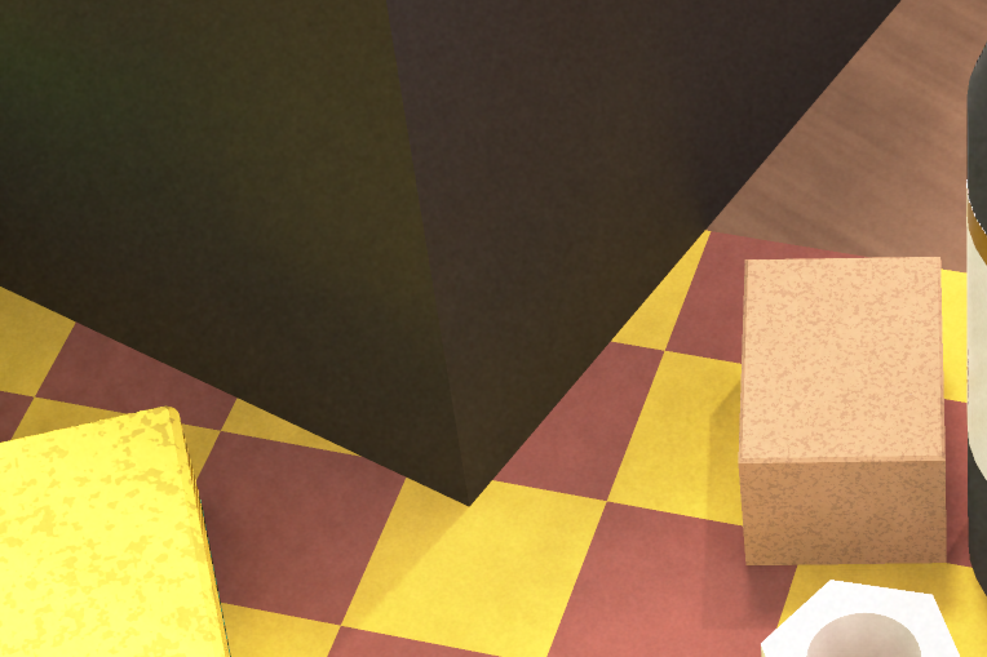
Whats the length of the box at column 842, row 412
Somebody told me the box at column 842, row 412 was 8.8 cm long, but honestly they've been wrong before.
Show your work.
Distance ≈ 76.3 cm
Edges: (838, 259), (843, 564)
Size in pixels = sqrt((843 - 838)^2 + (564 - 259)^2) = 305 px
Focal length ≈ 3400 px
True size = distance * size in pixels / focal length = 76.3 * 305 / 3400 = 6.8 cm
